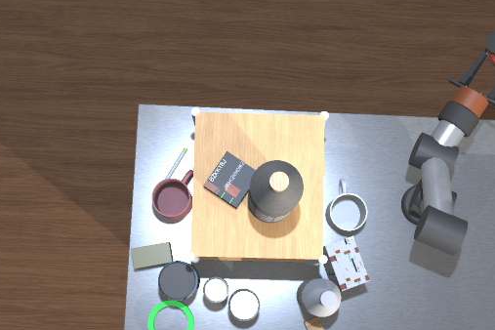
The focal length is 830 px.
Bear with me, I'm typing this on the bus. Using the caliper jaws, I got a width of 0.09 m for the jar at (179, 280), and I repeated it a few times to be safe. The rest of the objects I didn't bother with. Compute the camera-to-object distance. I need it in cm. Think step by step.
True span = 9.0 cm, as given
Edges: (158, 280), (199, 280)
Span in pixels = 199 - 158 = 41 px
Distance = focal length · true span / span in pixels = 830 · 9.0 / 41 = 182.2 cm
